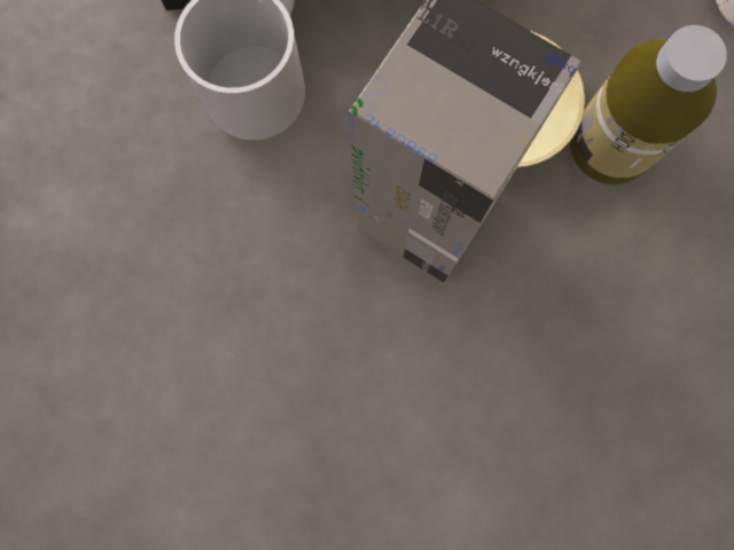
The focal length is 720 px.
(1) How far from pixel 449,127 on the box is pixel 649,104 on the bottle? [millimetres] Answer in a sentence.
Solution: I get 160 millimeters.
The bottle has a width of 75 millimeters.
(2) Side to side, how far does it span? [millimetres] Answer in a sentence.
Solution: No need to estimate: it's 75 millimeters.
